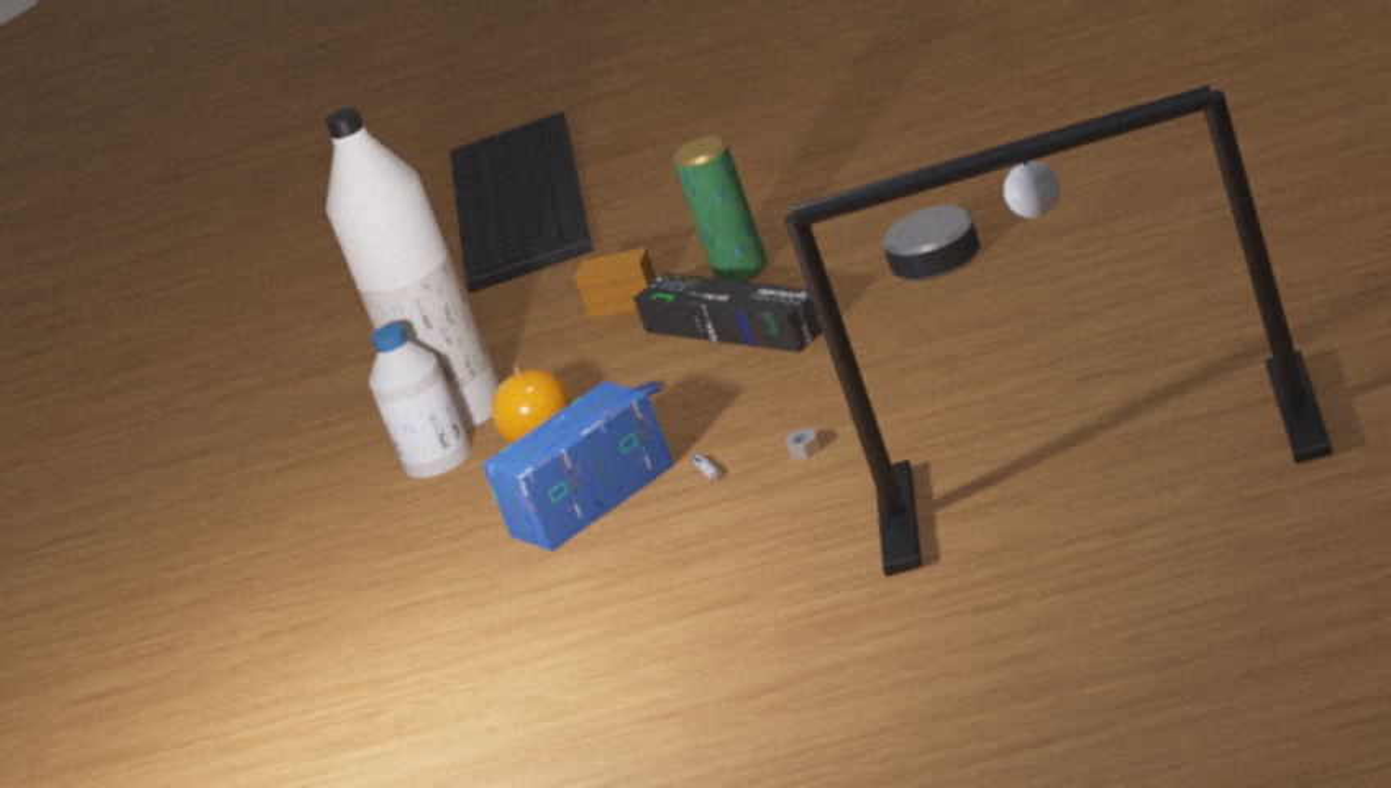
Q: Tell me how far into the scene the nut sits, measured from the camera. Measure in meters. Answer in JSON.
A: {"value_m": 3}
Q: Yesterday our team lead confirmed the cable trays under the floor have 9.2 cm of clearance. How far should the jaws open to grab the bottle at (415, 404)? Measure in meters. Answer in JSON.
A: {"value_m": 0.06}
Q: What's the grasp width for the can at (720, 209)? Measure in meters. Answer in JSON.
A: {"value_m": 0.05}
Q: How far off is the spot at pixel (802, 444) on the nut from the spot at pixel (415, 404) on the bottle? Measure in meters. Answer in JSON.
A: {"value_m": 0.38}
